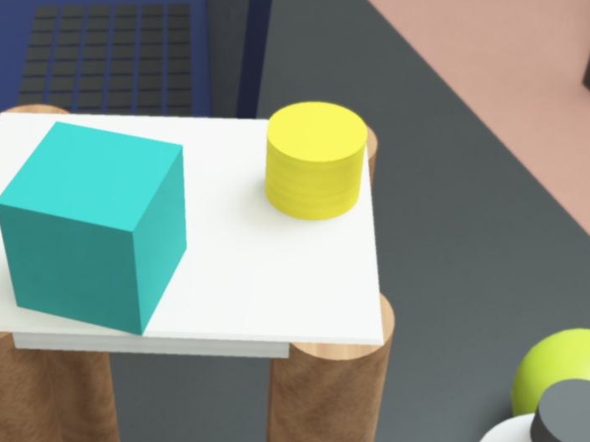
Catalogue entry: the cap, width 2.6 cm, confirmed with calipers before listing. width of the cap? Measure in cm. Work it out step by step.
True size ≈ 2.6 cm (as stated)
No estimate is needed, so the answer is 2.6 cm.
